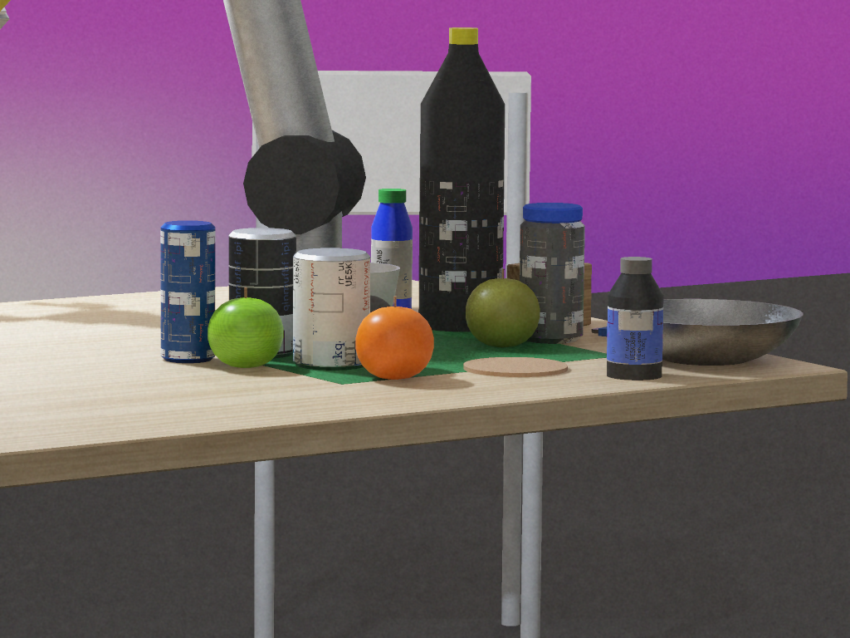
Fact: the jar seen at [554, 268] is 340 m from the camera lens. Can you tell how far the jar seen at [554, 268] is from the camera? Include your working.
340 m can't be right, so I'll go by the picture.
True span ≈ 14.2 cm
Opposite edges: (552, 203), (552, 343)
Span in pixels = 343 − 203 = 140 px
Focal length ≈ 3400 px
Depth = focal length × true span / span in pixels = 3400 × 14.2 / 140 = 344.9 cm
